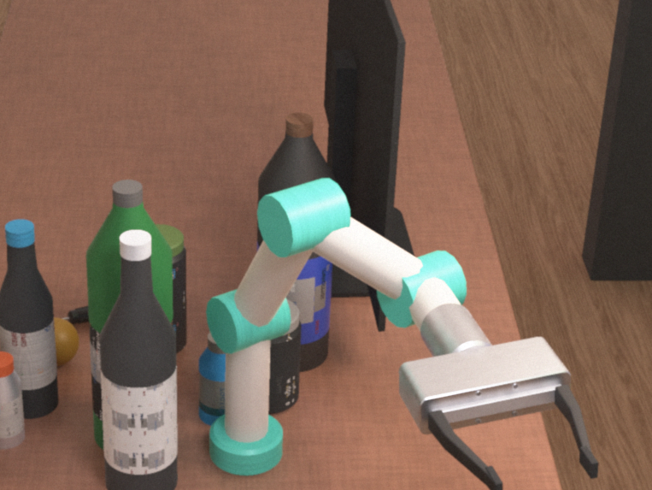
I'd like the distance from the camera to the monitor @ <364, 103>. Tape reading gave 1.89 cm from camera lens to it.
I think there's been a mix-up: it looks like 1.89 metres, not 1.89 cm.
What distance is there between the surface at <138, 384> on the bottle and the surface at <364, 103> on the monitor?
0.5 metres
